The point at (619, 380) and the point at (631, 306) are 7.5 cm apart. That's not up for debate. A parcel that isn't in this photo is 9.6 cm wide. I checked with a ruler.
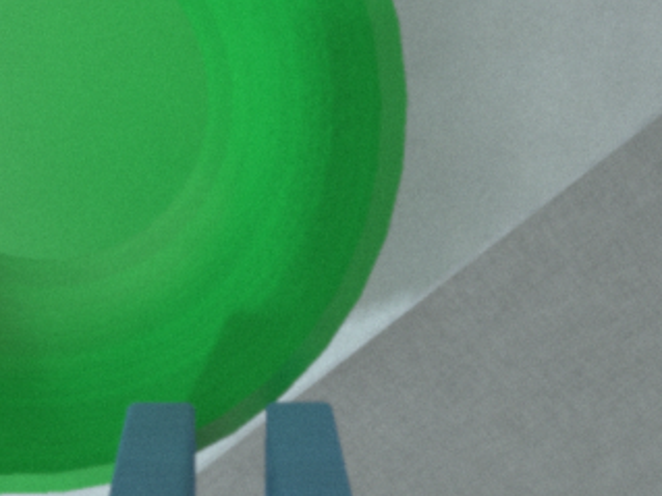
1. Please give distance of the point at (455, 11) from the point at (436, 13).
About 0.2 cm
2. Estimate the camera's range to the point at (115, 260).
About 9.8 cm
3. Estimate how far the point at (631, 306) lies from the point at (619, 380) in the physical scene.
7.5 cm
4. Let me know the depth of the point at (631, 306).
About 84.7 cm
